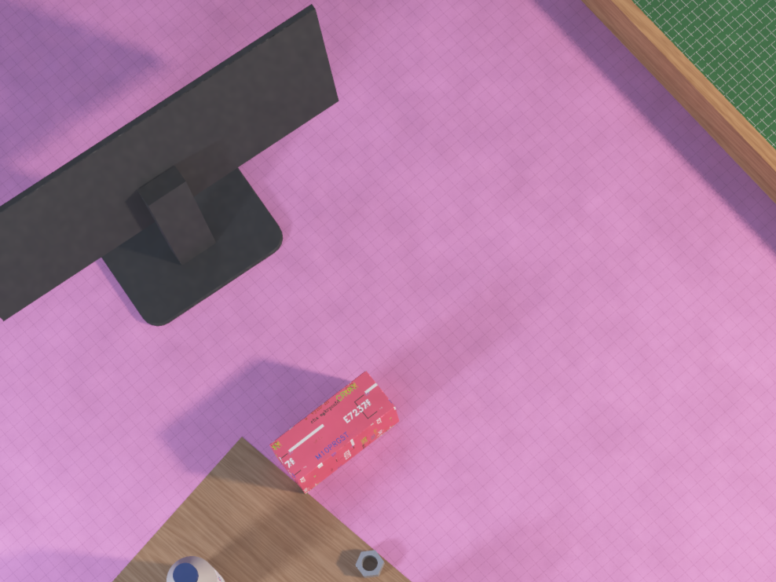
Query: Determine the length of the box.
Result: Approximately 0.16 m.
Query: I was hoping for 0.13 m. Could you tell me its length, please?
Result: Approximately 0.16 m.
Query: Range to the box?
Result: Approximately 2.96 m.
